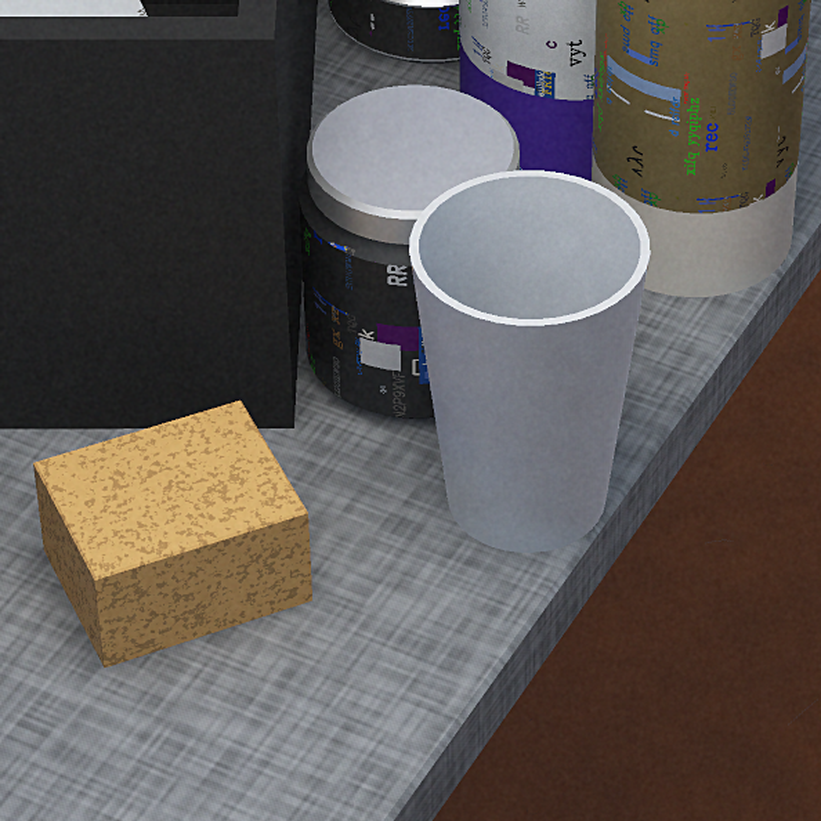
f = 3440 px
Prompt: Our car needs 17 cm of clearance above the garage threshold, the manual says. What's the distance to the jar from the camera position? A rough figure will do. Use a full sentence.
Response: Measured from the camera, the jar is 116 cm away.

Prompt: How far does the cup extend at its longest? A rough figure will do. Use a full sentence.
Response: The overall length of the cup works out to 13 cm.

